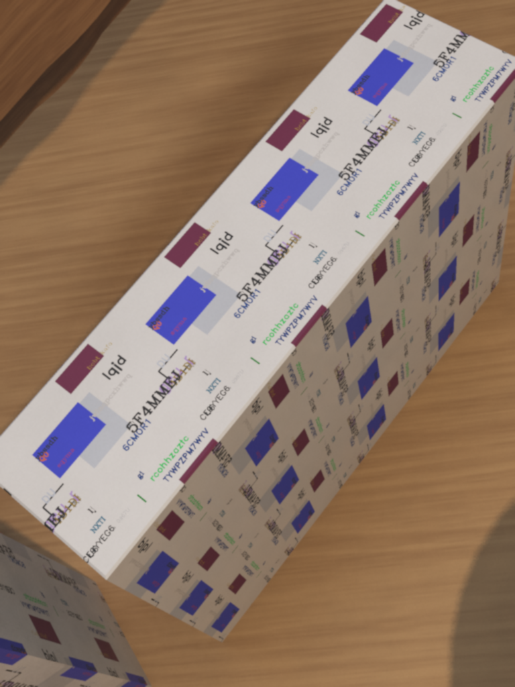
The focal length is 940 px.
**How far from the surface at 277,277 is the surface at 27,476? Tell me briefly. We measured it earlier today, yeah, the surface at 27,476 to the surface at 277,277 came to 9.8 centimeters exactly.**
Straight line: 9.8 centimeters.

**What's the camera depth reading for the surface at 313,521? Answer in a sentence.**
That's 42.5 centimeters.

